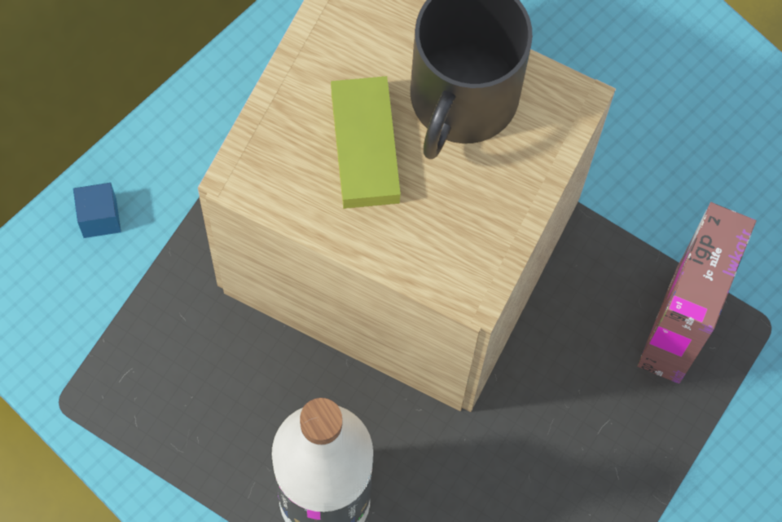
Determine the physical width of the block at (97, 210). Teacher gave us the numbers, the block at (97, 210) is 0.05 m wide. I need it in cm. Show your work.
Real span = 5.0 cm (from the question)
So the width is 5.0 cm.
